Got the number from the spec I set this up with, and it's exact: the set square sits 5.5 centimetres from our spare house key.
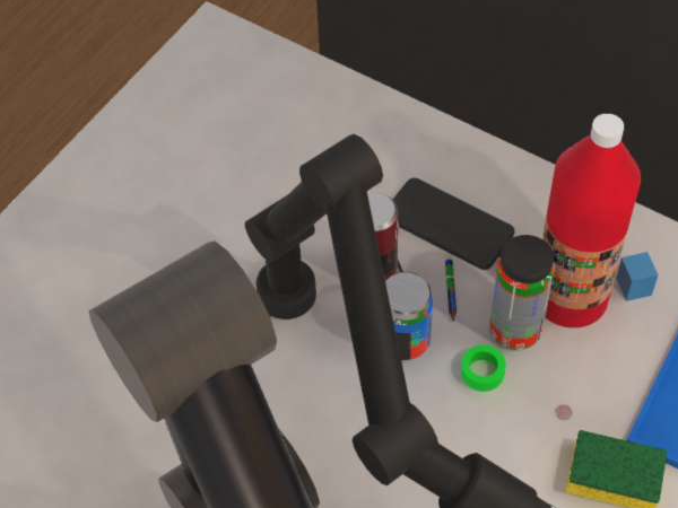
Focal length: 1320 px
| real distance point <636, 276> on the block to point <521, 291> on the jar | 18.2 centimetres |
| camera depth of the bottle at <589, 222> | 135.2 centimetres |
